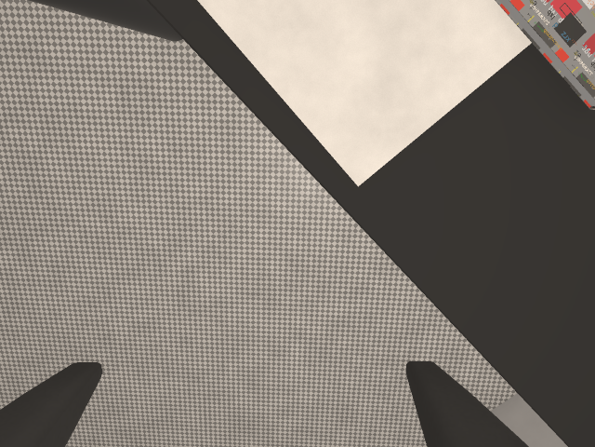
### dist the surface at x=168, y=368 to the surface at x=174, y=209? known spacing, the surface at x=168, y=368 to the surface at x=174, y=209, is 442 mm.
442 mm

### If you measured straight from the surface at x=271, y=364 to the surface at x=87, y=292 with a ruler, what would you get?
~503 mm

